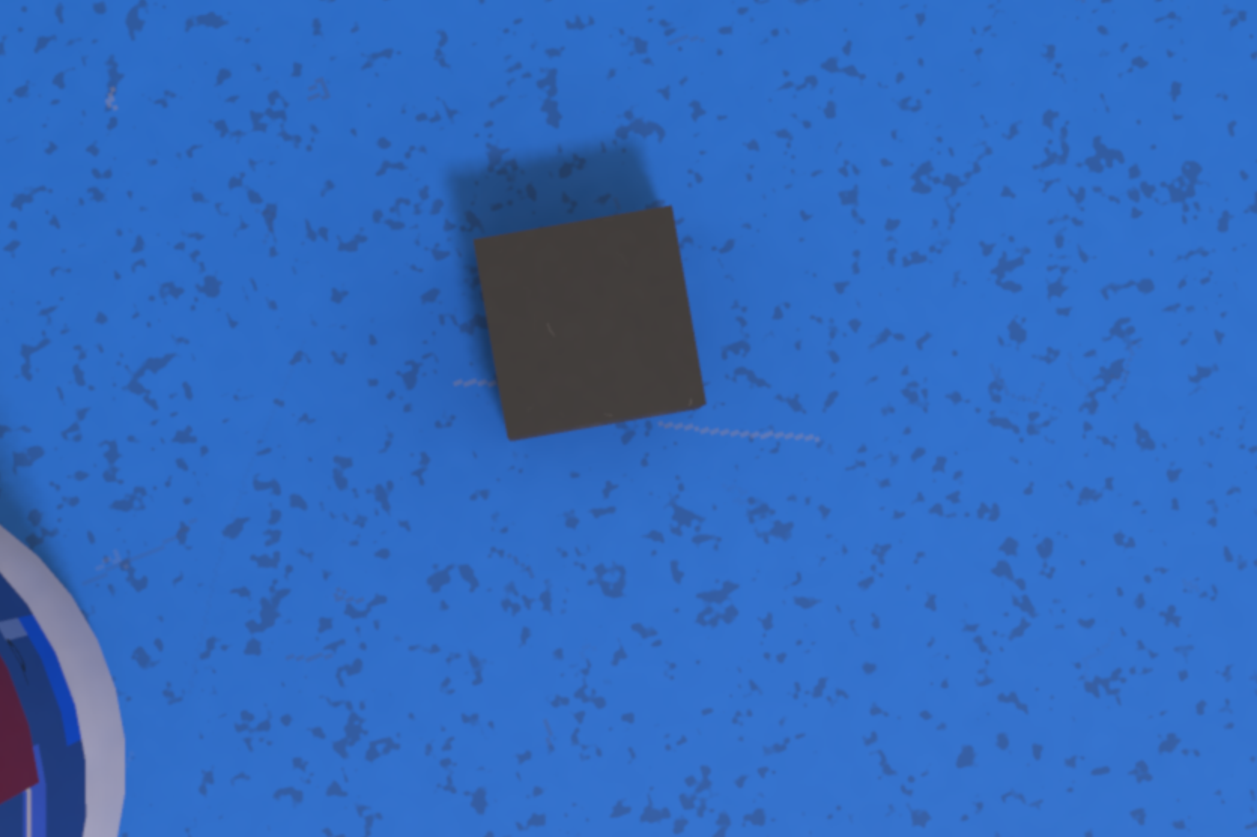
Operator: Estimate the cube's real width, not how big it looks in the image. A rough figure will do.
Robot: 0.03 m.
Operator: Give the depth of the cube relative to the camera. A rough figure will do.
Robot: 0.46 m.
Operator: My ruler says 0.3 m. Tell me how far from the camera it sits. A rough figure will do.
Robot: 0.3 m.
